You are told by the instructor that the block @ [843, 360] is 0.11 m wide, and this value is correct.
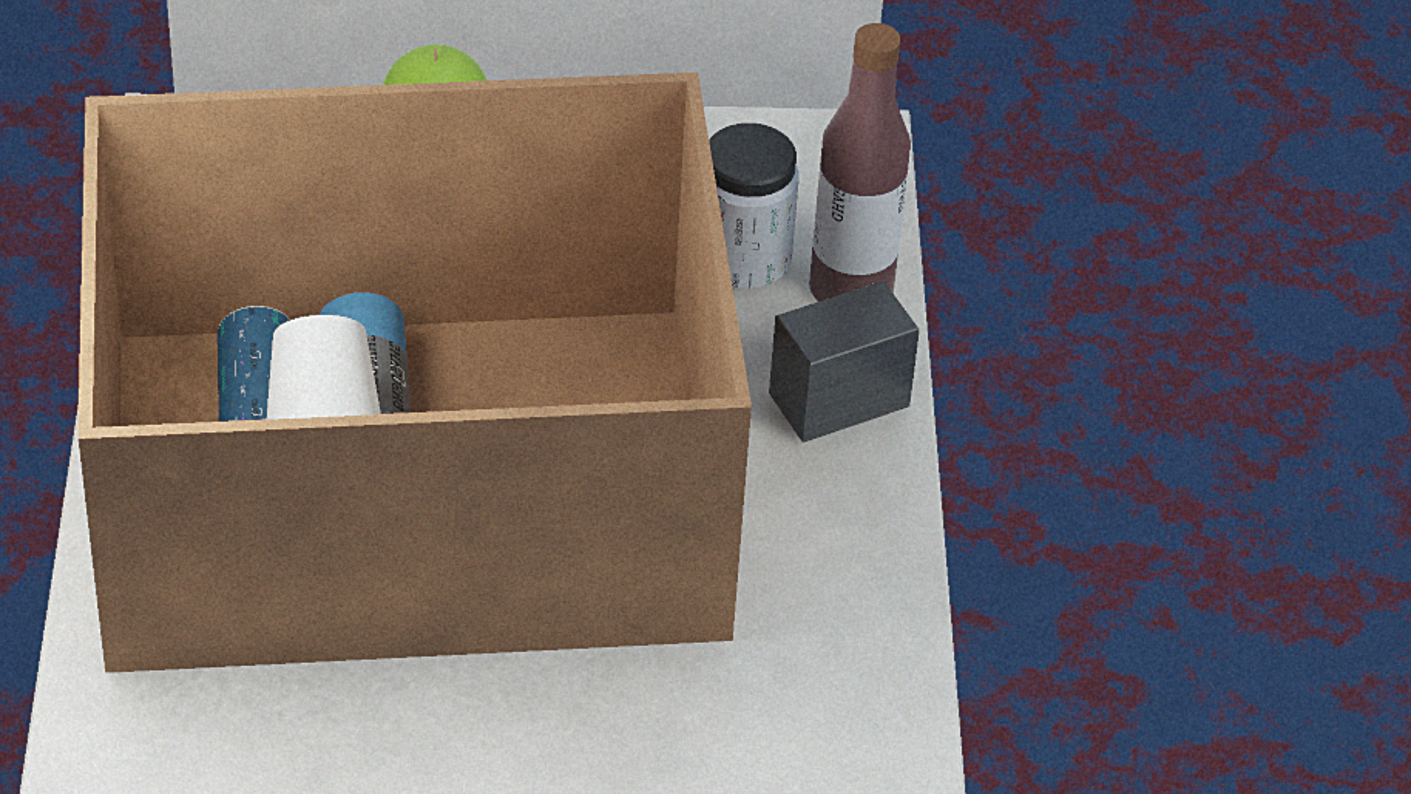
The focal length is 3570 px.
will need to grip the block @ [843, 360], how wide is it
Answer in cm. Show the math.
True size = 11.0 cm (given)
There's nothing to calculate: the width is 11.0 cm.
